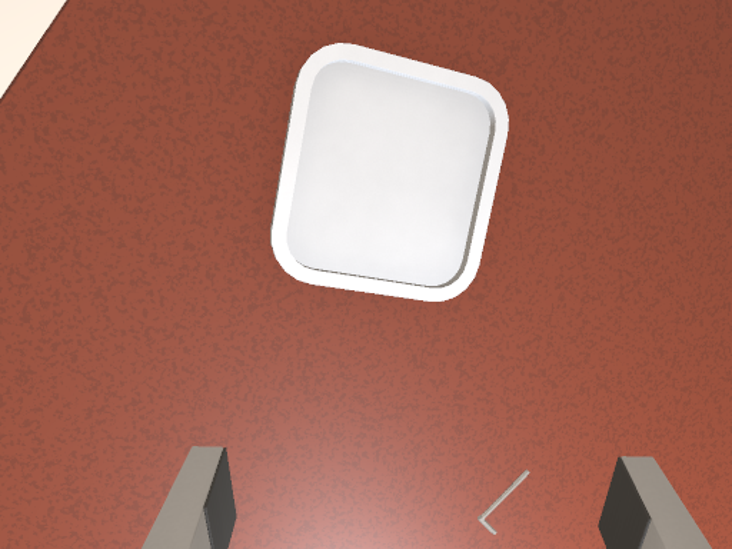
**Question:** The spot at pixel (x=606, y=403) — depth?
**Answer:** Around 39 centimetres.

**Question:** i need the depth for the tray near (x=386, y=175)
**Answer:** Maybe 32 centimetres.

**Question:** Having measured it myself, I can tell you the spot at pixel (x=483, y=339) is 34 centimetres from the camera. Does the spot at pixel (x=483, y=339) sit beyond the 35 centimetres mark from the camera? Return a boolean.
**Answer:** false

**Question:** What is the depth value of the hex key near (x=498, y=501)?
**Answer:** The depth is 36 centimetres.

